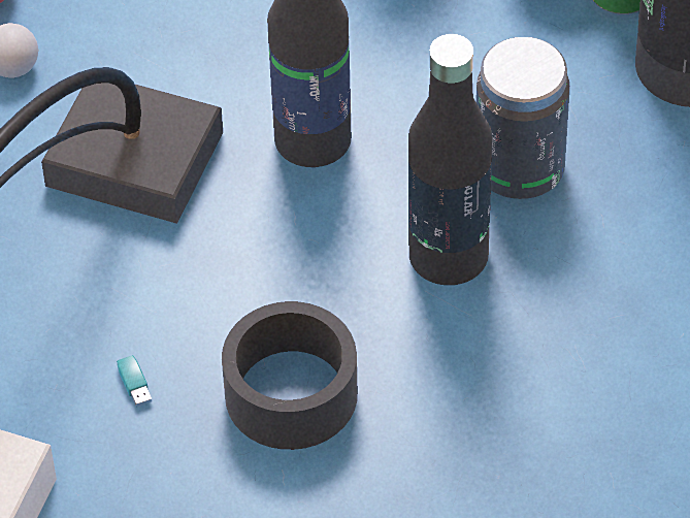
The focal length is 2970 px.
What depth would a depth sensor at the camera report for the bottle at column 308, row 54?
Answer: About 2.2 m
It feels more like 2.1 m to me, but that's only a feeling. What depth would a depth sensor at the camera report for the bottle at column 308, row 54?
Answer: About 2.2 m
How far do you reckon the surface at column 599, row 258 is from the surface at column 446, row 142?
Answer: About 0.2 m
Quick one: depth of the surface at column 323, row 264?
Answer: About 2.2 m
